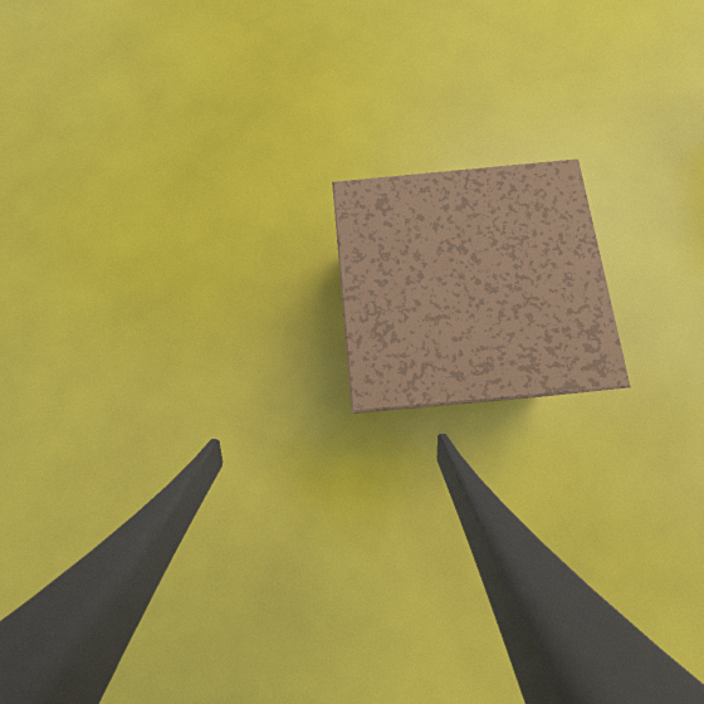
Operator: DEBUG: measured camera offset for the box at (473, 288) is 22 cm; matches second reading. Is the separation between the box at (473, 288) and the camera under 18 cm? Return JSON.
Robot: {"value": false}
